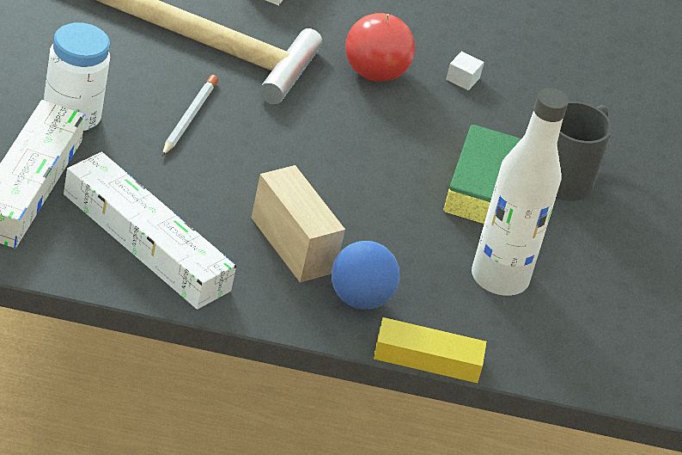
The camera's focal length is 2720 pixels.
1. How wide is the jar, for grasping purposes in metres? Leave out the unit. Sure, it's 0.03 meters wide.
0.03
